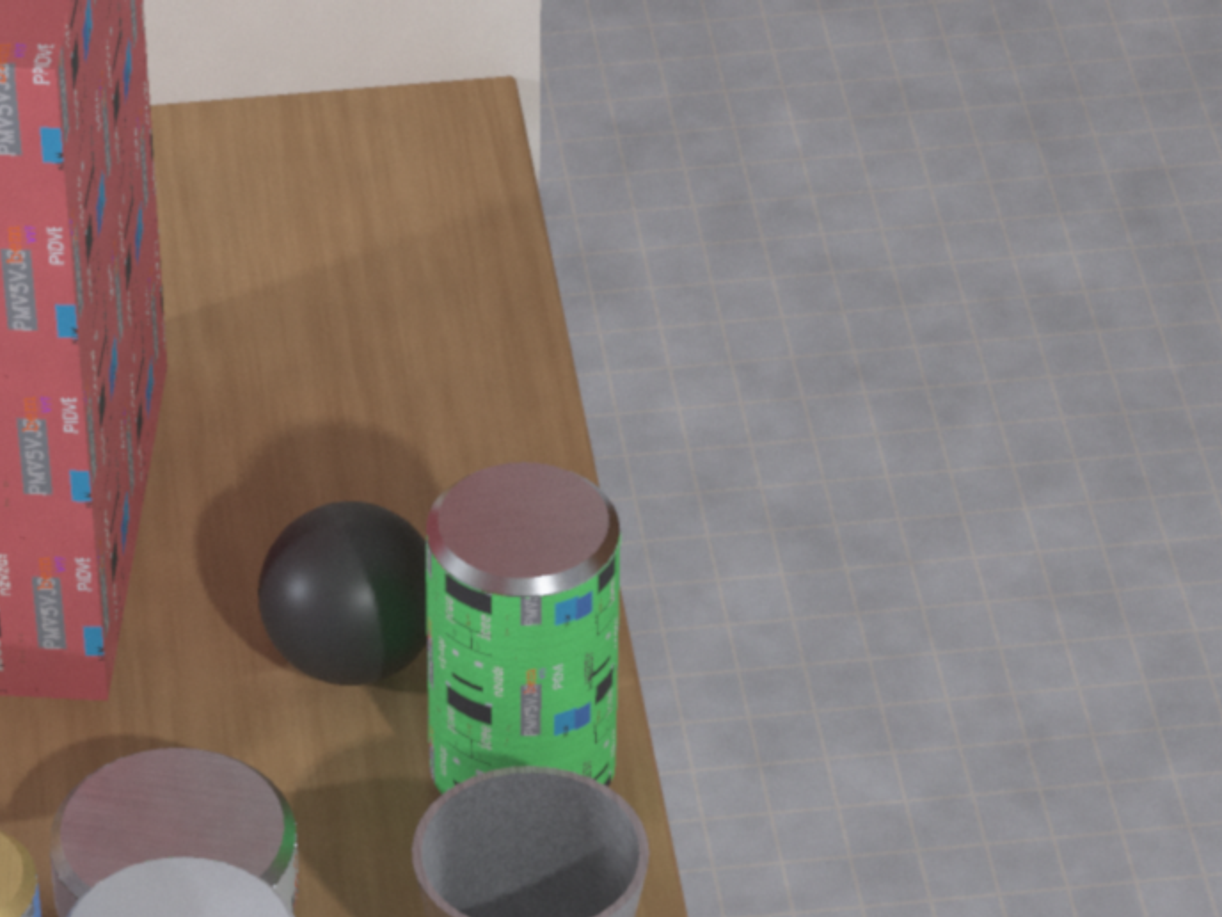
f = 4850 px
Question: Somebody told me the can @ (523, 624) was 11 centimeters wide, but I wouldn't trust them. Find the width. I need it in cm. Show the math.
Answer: Distance: about 165.6 cm
Opposite edges: (428, 629), (617, 629)
Apparent size = 617 - 428 = 189 px
Actual size = distance * apparent size / focal length = 165.6 * 189 / 4850 = 6.5 cm
